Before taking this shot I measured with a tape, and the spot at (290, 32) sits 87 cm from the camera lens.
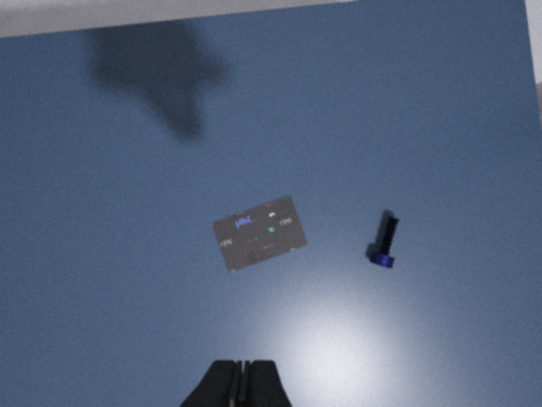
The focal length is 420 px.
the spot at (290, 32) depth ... 87 cm
